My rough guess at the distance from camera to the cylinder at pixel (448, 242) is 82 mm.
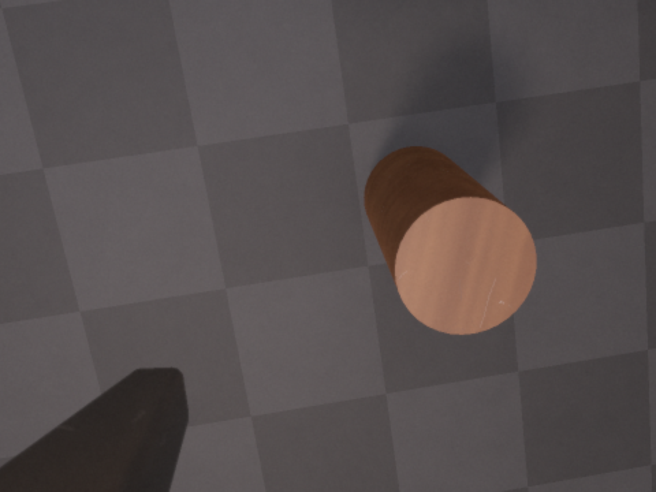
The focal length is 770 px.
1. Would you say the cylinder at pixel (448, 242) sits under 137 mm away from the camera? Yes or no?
no
